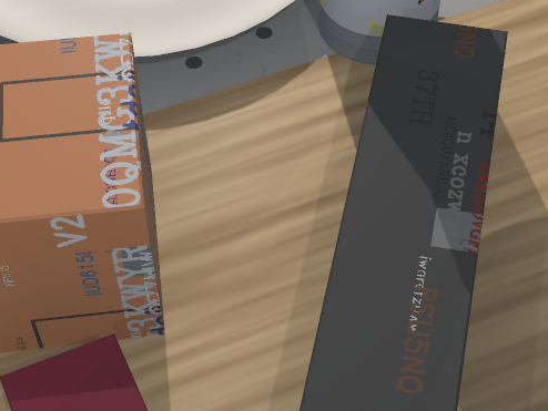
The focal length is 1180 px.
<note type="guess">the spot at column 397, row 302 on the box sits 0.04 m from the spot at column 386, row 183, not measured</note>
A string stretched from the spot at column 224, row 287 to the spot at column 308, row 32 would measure 0.124 m.
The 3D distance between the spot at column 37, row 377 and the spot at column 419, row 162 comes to 0.138 m.
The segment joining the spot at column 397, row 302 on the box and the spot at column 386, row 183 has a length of 0.045 m.
